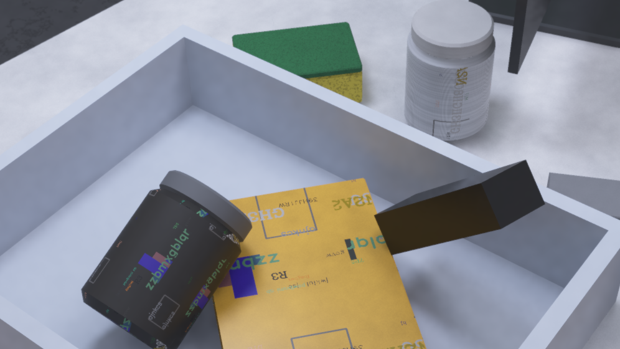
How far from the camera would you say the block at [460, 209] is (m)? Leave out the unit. 0.668
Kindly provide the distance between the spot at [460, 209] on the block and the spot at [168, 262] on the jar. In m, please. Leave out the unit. 0.188
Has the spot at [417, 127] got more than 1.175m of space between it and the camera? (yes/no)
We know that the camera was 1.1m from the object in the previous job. No
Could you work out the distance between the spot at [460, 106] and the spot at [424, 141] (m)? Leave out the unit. 0.093
